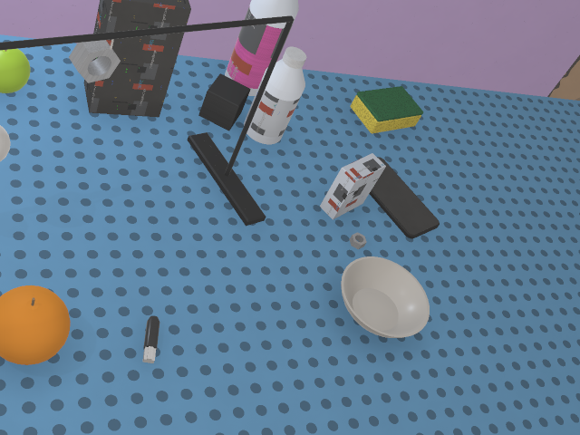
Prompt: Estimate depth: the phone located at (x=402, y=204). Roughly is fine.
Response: 109 cm

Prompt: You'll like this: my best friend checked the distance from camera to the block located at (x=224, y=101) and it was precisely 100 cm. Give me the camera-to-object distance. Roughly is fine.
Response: 100 cm

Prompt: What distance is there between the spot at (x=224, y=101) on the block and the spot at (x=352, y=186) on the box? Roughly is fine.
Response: 21 cm

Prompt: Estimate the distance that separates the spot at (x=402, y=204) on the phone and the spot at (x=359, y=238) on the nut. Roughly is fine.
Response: 11 cm

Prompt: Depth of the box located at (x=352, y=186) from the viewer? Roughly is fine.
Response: 94 cm

